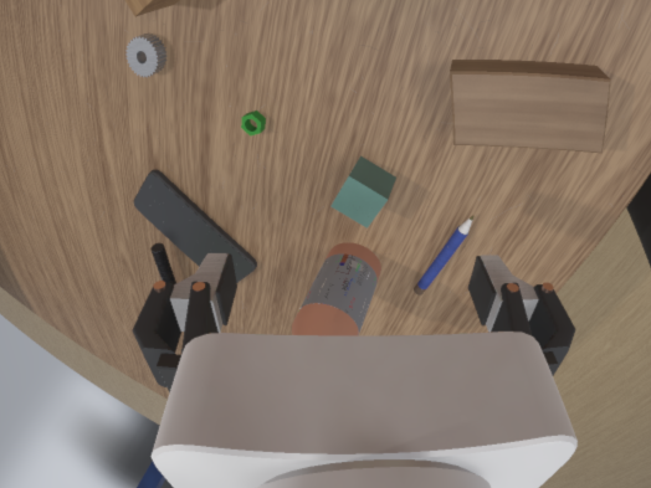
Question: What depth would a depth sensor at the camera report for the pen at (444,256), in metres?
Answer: The camera is 0.3 meters from the pen at (444,256).

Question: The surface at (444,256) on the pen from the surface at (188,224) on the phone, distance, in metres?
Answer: Estimated: 0.241 meters.

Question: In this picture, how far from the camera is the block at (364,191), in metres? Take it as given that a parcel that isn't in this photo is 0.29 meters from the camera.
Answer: Close to 0.263 meters.

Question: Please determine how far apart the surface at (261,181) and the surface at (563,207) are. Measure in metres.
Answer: It's about 0.234 meters.

